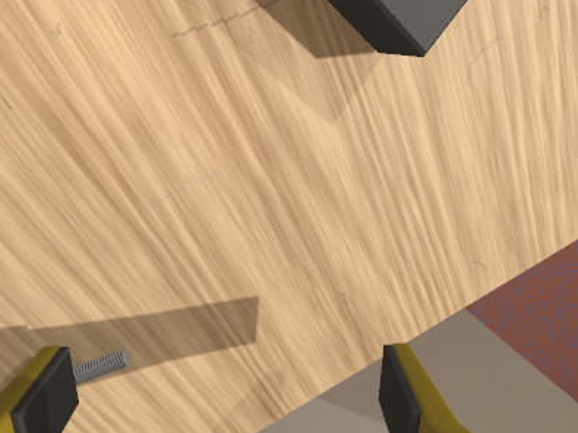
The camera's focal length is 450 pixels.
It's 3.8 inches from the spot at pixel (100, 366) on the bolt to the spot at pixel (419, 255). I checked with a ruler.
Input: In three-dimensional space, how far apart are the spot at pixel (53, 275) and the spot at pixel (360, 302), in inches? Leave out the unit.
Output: 3.4
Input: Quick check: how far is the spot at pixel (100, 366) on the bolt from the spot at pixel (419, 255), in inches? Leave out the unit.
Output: 3.8
